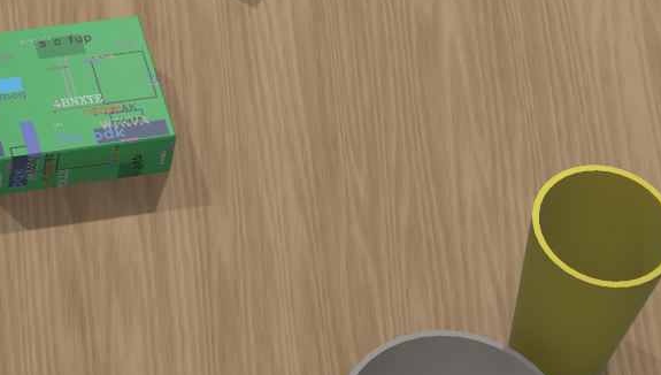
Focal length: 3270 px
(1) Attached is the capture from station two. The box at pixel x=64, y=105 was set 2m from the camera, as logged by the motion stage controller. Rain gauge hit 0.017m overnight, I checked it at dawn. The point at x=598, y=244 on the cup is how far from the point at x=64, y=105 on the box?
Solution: Straight line: 0.34m.
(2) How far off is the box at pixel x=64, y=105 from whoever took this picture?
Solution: You said it's 2m.
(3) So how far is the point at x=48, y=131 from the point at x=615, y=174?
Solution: 0.35m
